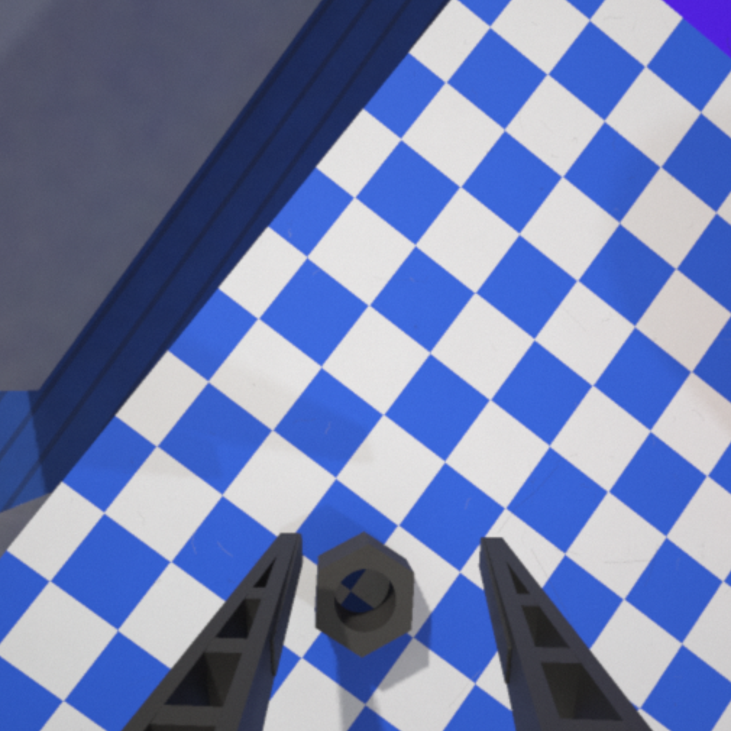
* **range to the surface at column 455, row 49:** 17.5 cm
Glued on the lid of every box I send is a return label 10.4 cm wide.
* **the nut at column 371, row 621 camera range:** 15.8 cm
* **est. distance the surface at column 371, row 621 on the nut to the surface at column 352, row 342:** 7.8 cm
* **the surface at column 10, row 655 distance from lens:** 15.6 cm
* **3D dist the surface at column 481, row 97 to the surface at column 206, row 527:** 15.1 cm
